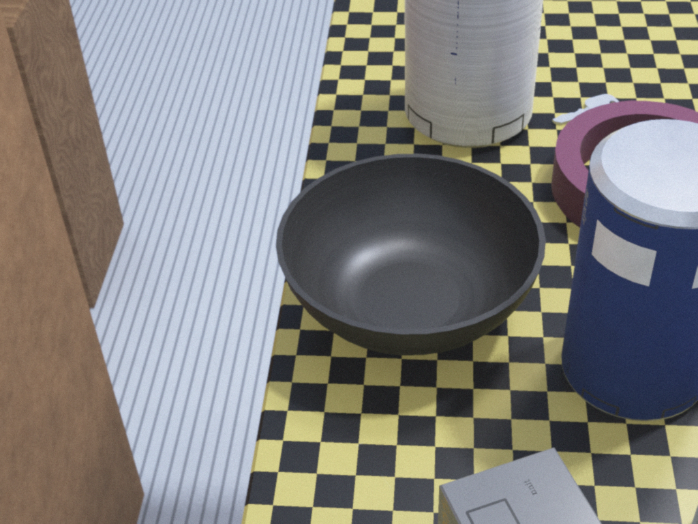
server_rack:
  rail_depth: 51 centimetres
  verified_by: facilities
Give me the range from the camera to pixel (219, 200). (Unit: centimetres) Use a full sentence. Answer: The depth of pixel (219, 200) is 203.8 centimetres.
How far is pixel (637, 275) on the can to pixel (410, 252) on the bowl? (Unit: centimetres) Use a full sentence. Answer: Between pixel (637, 275) on the can and pixel (410, 252) on the bowl, the distance is 16.2 centimetres.
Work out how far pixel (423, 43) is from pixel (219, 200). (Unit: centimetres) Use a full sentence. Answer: From pixel (423, 43) to pixel (219, 200) it is 148.5 centimetres.
